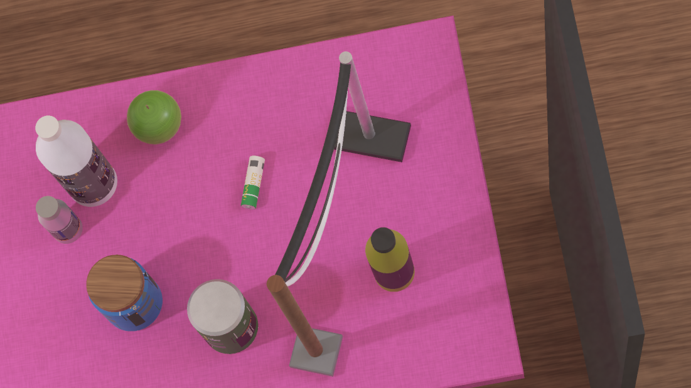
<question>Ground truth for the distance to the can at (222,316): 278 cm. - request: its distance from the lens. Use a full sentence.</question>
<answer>Relative to the camera, the can at (222,316) sits at a depth of 278 cm.</answer>
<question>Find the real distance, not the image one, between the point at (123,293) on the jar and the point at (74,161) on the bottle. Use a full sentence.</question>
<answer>The direct distance between the point at (123,293) on the jar and the point at (74,161) on the bottle works out to 23 cm.</answer>
